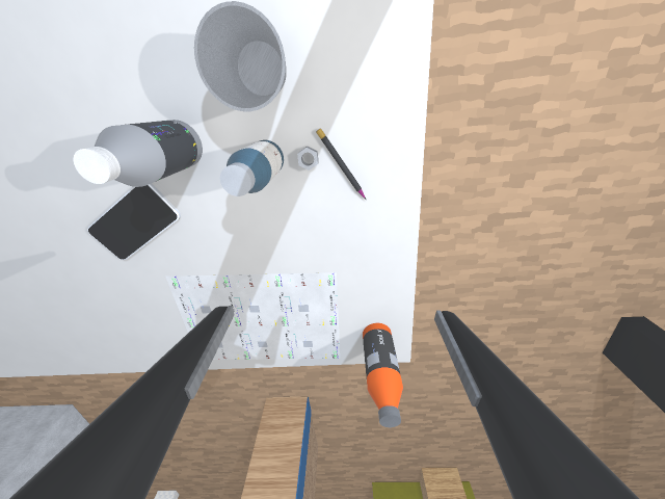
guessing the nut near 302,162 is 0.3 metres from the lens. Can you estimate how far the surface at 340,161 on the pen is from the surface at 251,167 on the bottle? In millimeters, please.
roughly 133 millimetres
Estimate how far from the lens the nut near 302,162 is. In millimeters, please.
roughly 361 millimetres
